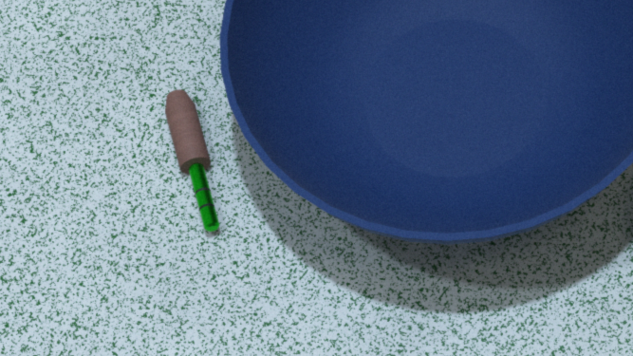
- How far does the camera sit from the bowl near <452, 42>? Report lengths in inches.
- The camera is separated from the bowl near <452, 42> by 35.4 inches.
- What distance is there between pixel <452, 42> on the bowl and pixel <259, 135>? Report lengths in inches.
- In the real scene, pixel <452, 42> on the bowl and pixel <259, 135> are separated by 4.2 inches, point to point.
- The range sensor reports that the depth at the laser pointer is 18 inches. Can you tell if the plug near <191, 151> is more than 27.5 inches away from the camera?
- yes
